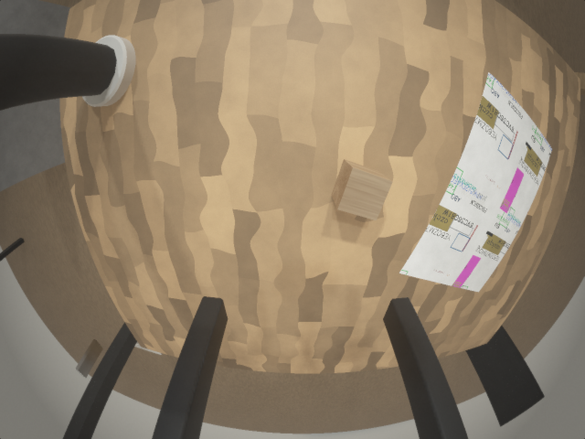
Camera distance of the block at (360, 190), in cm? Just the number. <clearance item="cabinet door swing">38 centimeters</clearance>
19.3

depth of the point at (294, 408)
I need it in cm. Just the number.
198

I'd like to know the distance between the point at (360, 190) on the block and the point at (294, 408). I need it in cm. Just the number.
282.9

